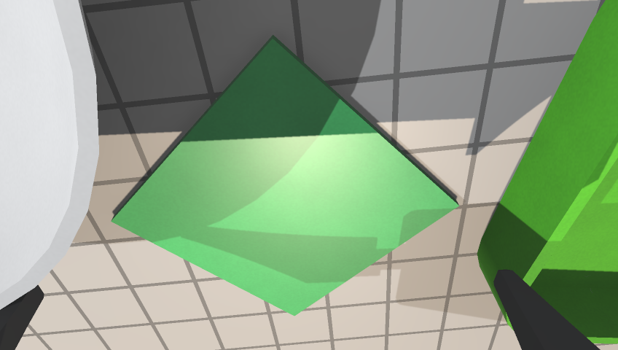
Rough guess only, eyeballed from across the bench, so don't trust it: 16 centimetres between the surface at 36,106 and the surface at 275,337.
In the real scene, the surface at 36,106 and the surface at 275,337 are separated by 12.3 centimetres, point to point.
